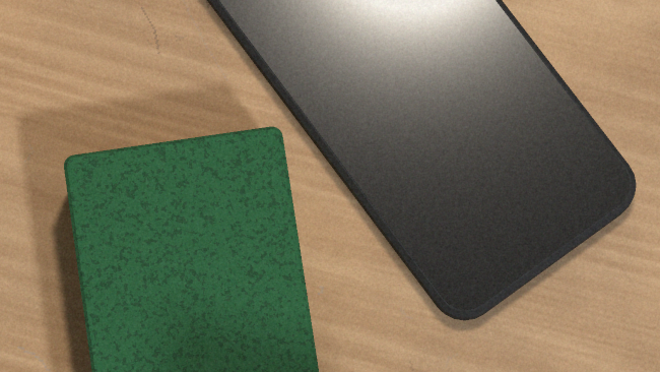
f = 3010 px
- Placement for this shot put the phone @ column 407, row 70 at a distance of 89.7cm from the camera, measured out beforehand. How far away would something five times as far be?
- 448.5cm.
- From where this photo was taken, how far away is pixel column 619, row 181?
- 89.1cm.
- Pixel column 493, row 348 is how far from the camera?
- 88.8cm.
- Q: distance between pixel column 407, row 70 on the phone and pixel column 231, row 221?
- 7.7cm.
